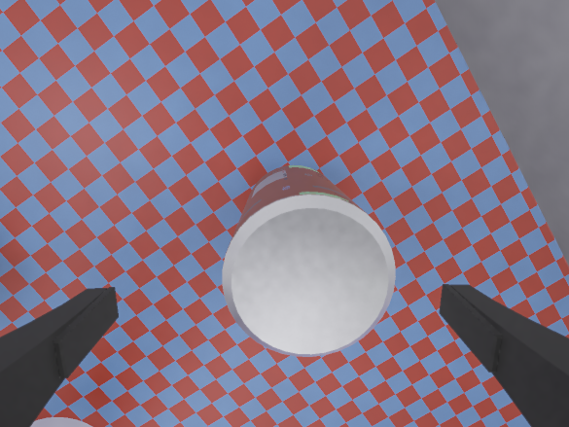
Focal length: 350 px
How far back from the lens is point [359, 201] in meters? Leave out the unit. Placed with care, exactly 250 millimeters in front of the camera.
0.25
